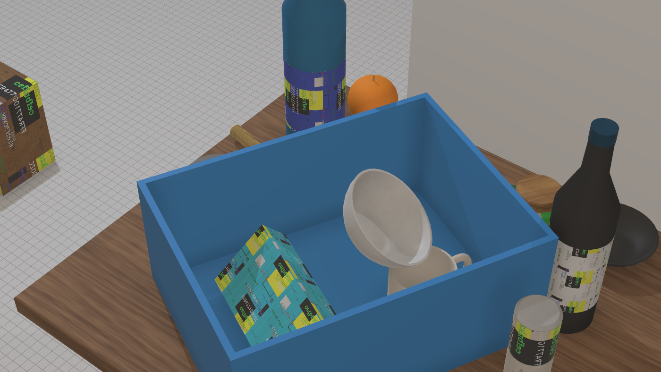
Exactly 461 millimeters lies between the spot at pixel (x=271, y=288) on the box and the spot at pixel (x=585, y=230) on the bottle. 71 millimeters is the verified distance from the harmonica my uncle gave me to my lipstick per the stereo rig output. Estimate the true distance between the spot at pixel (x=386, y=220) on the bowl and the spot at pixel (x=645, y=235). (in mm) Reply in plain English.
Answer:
Straight line: 453 millimeters.
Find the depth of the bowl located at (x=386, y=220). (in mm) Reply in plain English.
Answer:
1631 millimeters.
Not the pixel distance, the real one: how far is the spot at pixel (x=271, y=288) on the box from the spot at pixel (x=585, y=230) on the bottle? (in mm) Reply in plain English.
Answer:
461 millimeters, going by the figure you gave.
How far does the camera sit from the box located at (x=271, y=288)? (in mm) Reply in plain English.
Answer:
That's 1564 millimeters.
